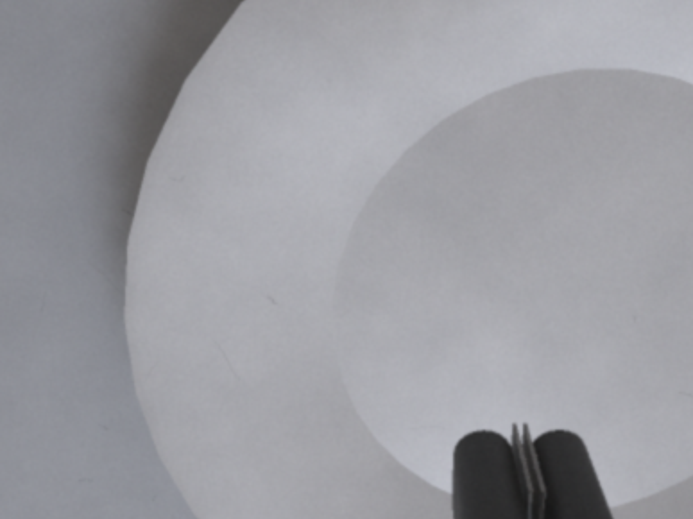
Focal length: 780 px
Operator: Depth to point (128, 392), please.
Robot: roughly 22.4 cm
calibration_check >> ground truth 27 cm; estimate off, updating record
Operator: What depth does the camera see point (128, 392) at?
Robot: 27 cm
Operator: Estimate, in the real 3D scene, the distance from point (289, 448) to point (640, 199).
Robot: roughly 14 cm
